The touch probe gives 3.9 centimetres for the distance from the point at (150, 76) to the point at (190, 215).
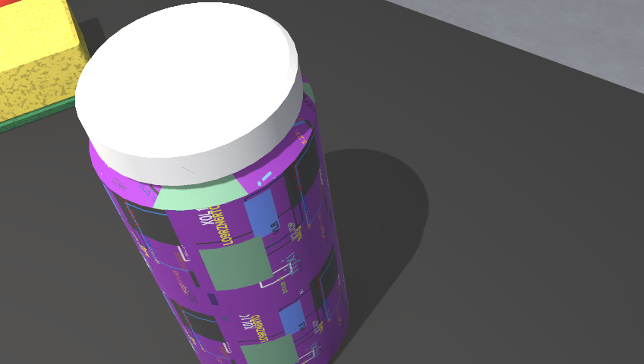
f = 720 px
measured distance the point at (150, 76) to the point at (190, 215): 3.9 centimetres
